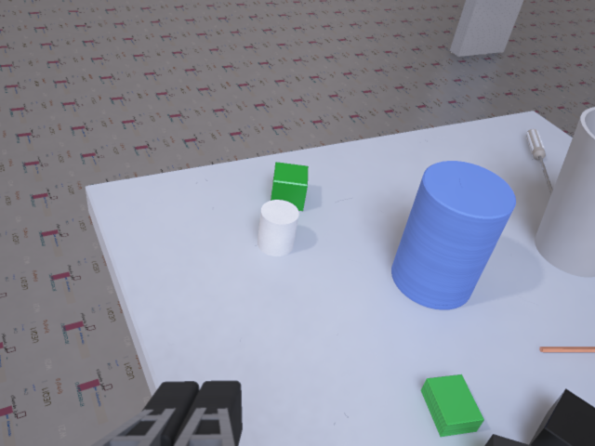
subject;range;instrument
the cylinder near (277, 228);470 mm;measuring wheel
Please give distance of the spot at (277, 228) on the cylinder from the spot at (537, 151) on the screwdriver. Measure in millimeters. 374
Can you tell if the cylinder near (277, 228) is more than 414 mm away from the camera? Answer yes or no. Yes.
